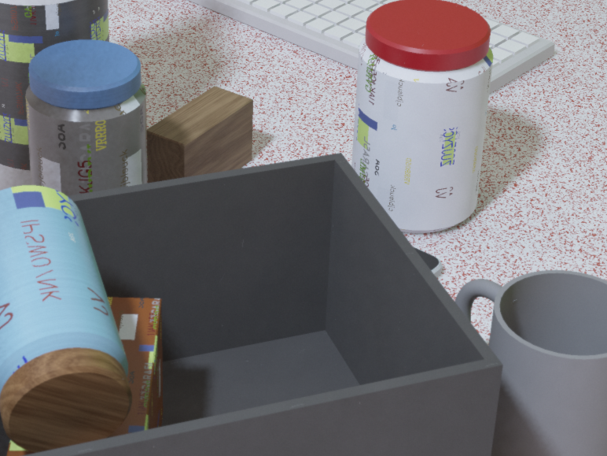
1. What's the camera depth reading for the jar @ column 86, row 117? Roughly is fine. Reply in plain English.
I'd say 90 cm.
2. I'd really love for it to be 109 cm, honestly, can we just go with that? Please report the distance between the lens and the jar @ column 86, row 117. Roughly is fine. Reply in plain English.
Its depth is about 90 cm.
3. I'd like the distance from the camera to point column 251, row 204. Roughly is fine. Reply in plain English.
Depth: 86 cm.
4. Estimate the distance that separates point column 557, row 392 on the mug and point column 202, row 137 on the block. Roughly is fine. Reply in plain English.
My estimate is 34 cm.
